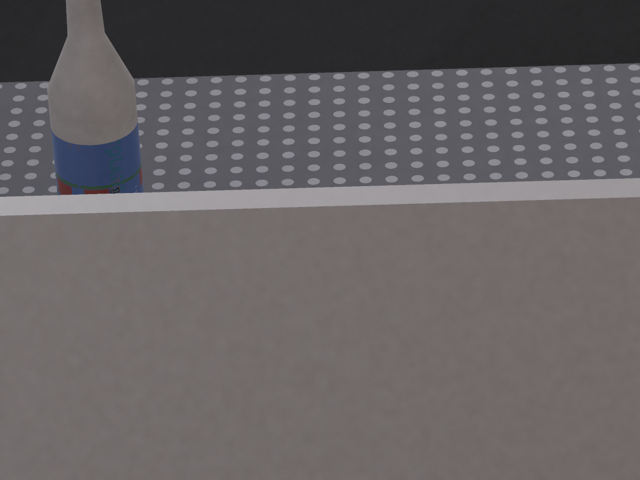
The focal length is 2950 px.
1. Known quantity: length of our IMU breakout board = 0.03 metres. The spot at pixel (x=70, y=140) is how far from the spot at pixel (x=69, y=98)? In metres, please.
It's about 0.04 metres.
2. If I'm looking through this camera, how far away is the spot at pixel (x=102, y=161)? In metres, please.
I'd say 2.55 metres.
